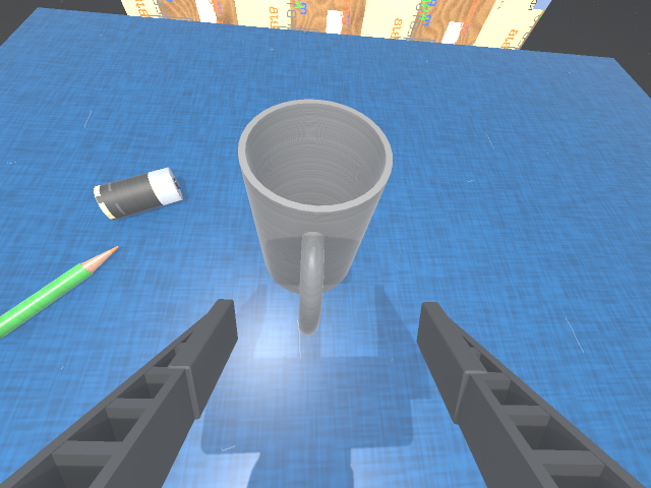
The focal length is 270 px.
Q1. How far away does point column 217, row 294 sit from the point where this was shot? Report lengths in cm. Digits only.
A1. 19.1

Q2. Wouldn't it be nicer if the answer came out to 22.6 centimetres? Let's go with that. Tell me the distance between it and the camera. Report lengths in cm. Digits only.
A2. 19.1

